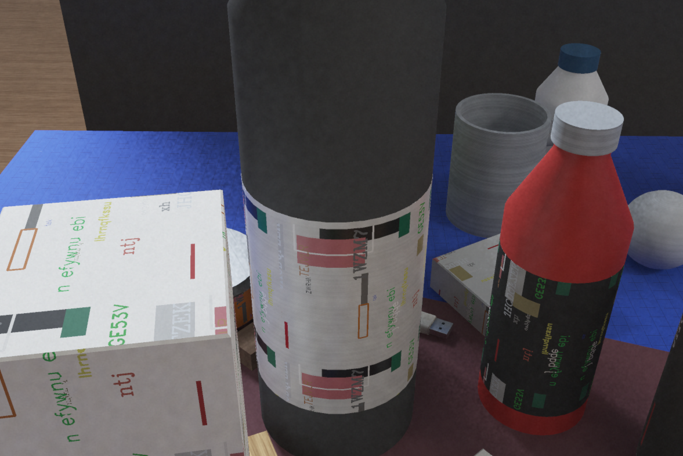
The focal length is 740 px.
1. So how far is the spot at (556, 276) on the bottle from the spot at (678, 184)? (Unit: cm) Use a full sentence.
Measured in 3D, the distance from the spot at (556, 276) on the bottle to the spot at (678, 184) is 35.1 cm.
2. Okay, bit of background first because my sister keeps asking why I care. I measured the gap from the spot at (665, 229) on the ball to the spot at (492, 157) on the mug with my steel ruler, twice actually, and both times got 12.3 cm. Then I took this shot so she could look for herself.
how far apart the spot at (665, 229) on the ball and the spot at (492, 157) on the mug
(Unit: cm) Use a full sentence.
Measured in 3D, the distance from the spot at (665, 229) on the ball to the spot at (492, 157) on the mug is 12.3 cm.
